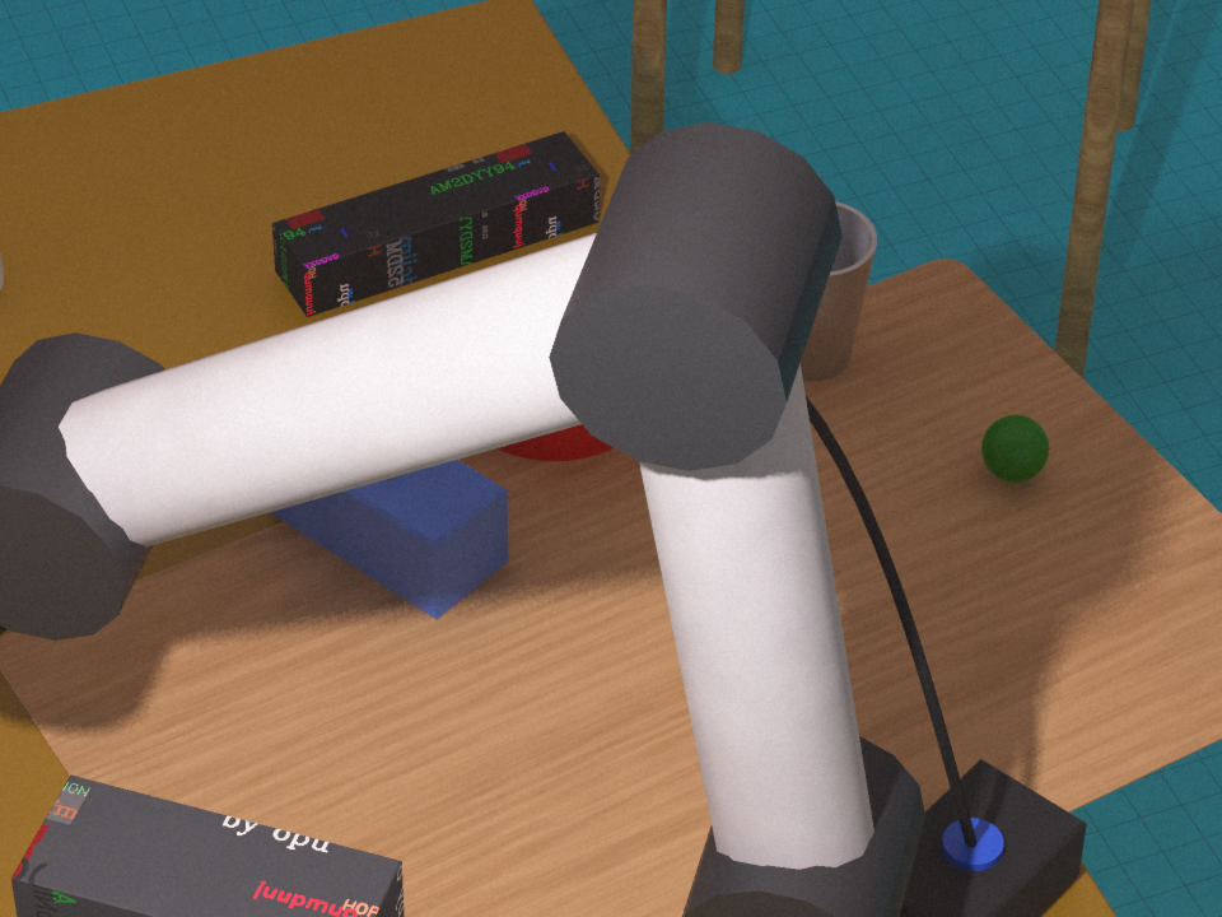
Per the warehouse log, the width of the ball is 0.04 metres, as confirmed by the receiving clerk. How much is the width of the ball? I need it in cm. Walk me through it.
True size = 4.0 cm (given)
No estimate is needed, so the answer is 4.0 cm.
